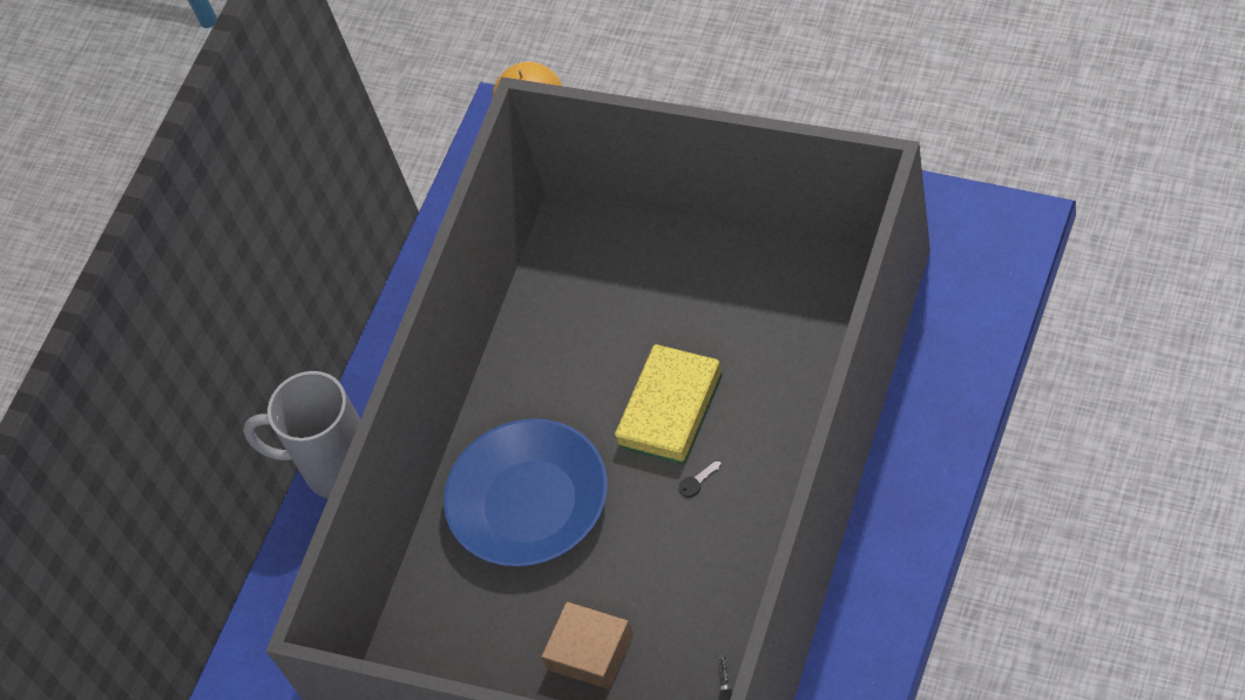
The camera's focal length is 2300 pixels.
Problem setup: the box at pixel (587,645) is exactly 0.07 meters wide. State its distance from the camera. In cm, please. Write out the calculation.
True size = 7.0 cm (as stated)
Opposite edges: (551, 633), (622, 656)
Size in pixels = √((622 - 551)² + (656 - 633)²) = 75 px
Depth = focal length · true size / size in pixels = 2300 · 7.0 / 75 = 214.7 cm
